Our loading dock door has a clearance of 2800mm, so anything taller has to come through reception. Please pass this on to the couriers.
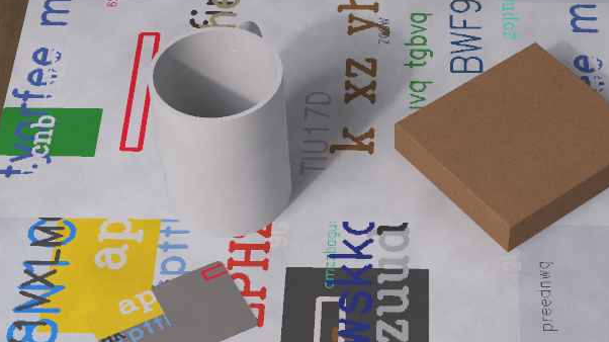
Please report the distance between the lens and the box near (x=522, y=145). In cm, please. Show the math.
Actual span ≈ 12.0 cm
Endpoints: (444, 192), (598, 93)
Apparent span = √((598 − 444)² + (192 − 93)²) = 183 px
Focal length ≈ 1600 px
Distance from the camera = focal length × actual span ÷ apparent span = 1600 × 12.0 ÷ 183 = 104.9 cm
